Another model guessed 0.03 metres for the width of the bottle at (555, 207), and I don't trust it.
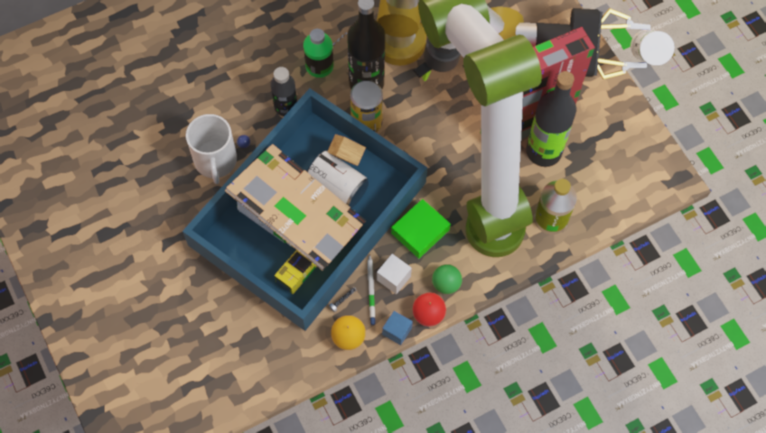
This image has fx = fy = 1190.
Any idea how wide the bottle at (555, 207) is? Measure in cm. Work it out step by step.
Distance: about 230.0 cm
Edges: (539, 201), (571, 211)
Apparent size = sqrt((571 - 539)^2 + (211 - 201)^2) = 34 px
True size = distance * apparent size / focal length = 230.0 * 34 / 1190 = 6.6 cm
